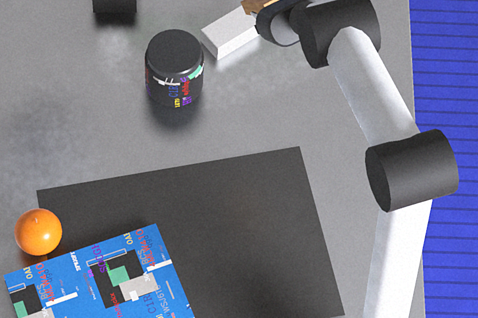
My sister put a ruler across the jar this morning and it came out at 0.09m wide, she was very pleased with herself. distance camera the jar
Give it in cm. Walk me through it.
Real size = 9.0 cm (from the question)
Edges: (144, 67), (203, 67)
Size in pixels = 203 - 144 = 59 px
Focal length ≈ 1450 px
Depth = focal length * real size / size in pixels = 1450 * 9.0 / 59 = 221.2 cm
